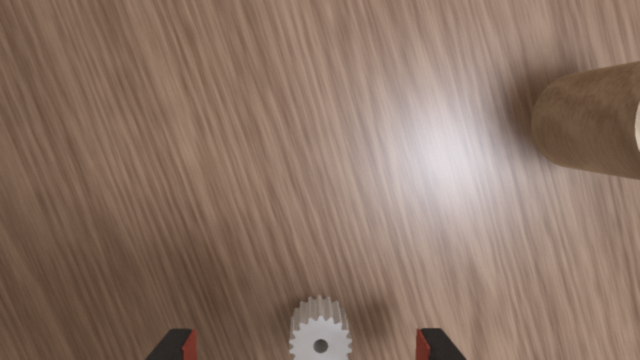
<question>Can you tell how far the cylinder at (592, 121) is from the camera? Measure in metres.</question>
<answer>Maybe 0.144 meters.</answer>
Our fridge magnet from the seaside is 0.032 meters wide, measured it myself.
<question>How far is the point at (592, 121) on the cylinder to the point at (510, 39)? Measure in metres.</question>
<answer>Somewhere around 0.054 meters.</answer>
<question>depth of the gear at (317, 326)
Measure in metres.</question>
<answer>I'd estimate 0.17 meters.</answer>
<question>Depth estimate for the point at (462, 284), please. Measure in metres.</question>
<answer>Its depth is about 0.192 meters.</answer>
